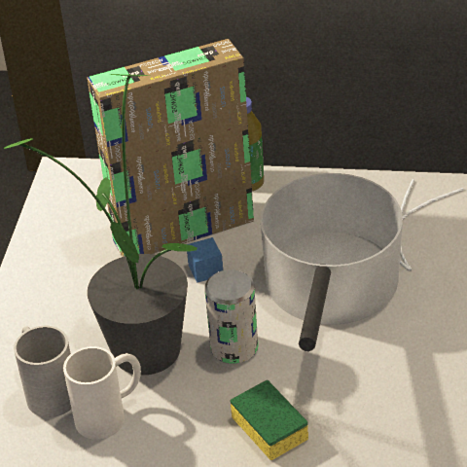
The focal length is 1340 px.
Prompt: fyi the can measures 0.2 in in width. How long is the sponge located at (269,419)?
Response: 0.3 ft

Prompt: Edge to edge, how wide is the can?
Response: I think there's been a mix-up: it looks like 0.2 ft, not 0.2 in.

